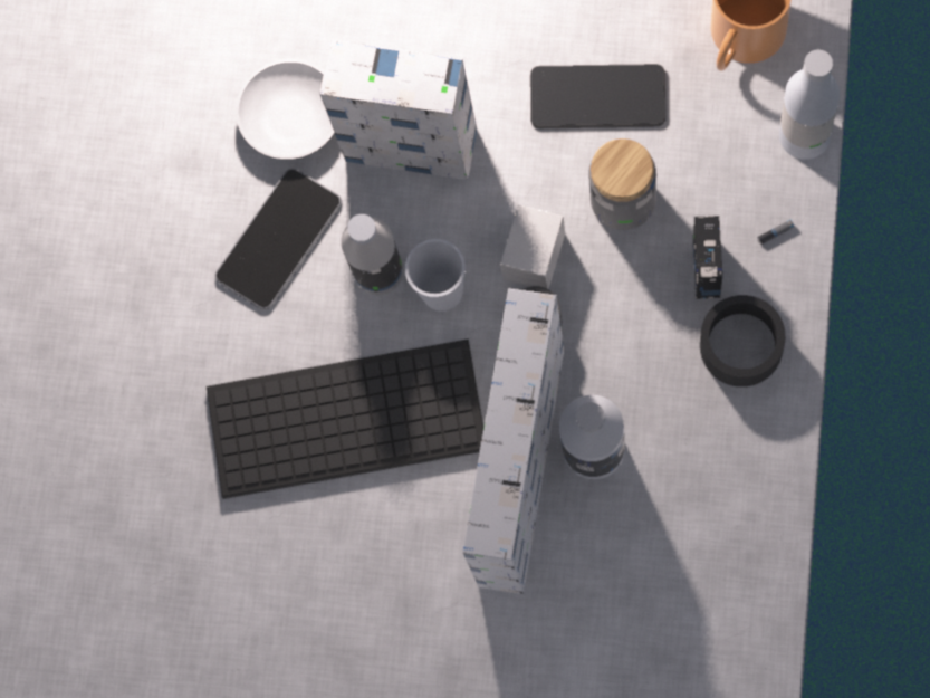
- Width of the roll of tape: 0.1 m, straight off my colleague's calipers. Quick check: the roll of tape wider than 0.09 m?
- Yes
